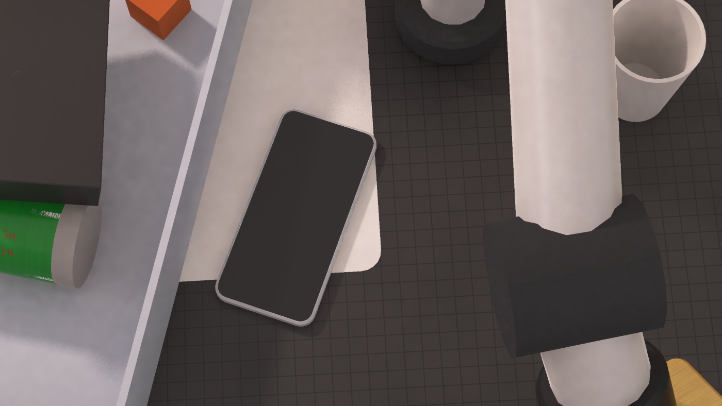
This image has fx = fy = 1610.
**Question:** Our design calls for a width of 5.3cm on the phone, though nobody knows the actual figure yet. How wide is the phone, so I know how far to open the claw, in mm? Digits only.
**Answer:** 74

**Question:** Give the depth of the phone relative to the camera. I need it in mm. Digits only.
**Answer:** 1146

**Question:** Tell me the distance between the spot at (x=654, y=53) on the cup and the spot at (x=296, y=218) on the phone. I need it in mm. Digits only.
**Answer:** 287

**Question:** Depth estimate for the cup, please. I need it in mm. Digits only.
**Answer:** 1170

